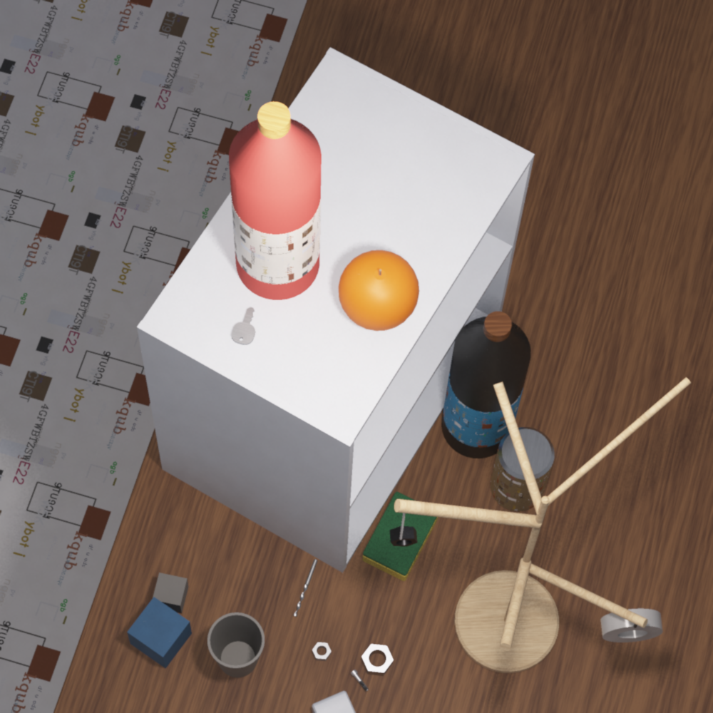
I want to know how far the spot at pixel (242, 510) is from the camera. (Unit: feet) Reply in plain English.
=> Roughly 8.4ft.
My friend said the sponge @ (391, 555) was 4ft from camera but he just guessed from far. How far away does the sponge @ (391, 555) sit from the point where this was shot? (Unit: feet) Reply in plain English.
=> Around 8.4ft.
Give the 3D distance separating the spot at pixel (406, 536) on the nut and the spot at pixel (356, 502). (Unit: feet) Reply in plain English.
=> It comes to 1.2ft.
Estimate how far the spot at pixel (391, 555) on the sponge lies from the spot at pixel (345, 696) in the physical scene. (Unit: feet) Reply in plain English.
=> My estimate is 0.6ft.
